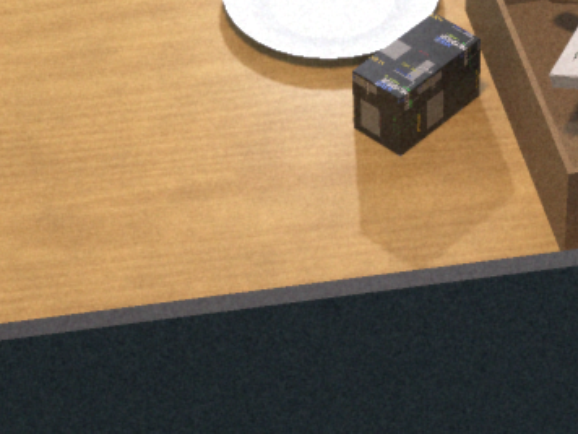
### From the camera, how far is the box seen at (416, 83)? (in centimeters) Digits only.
255

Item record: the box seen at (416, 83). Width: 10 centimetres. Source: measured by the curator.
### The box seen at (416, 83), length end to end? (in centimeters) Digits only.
16

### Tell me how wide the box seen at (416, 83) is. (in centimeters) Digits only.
10

